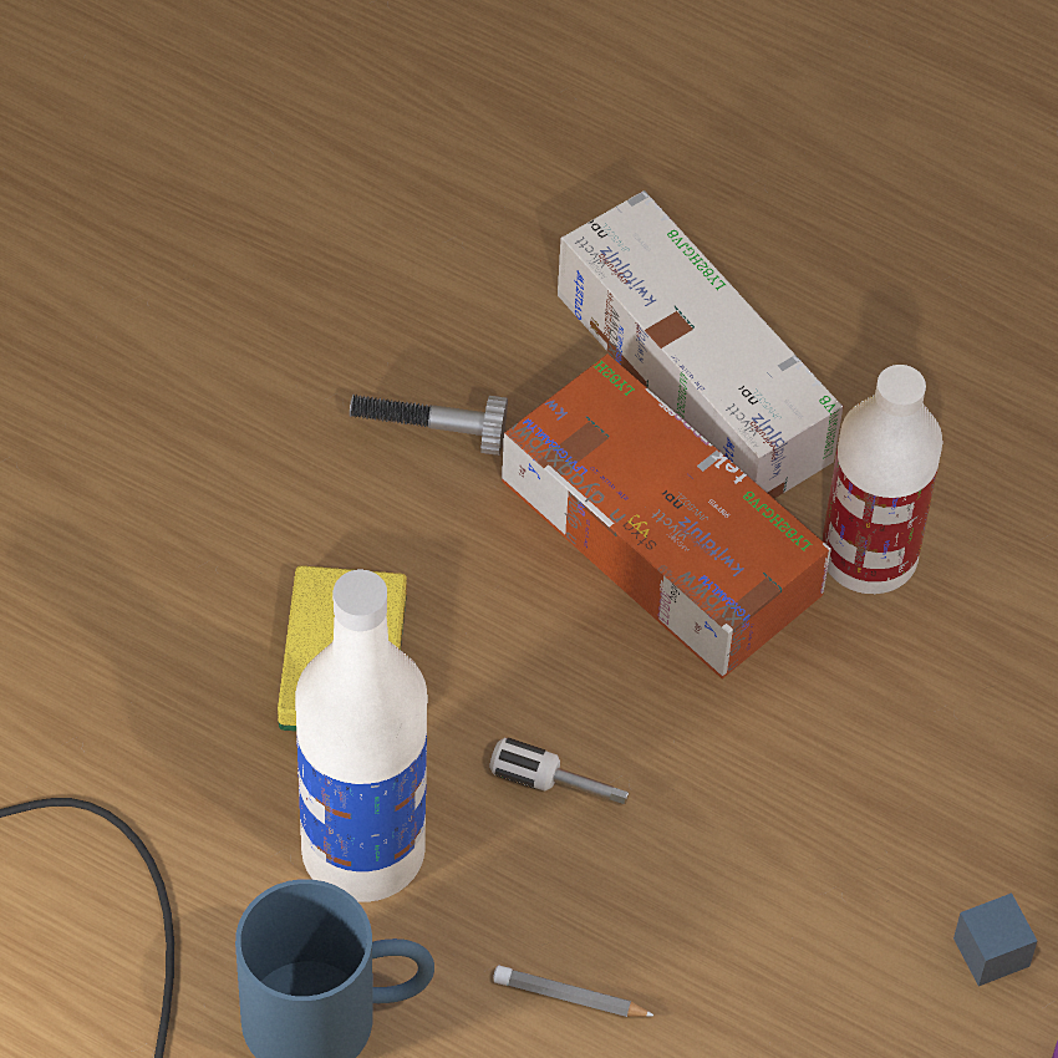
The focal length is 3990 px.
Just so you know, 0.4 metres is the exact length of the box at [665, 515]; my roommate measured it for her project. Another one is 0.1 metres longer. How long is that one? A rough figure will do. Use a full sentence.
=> It works out to 0.5 metres.
